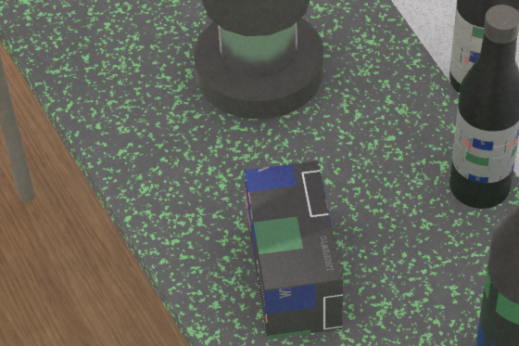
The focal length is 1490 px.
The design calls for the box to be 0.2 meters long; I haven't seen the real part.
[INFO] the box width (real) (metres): 0.07
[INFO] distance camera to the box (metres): 1.32
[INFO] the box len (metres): 0.16
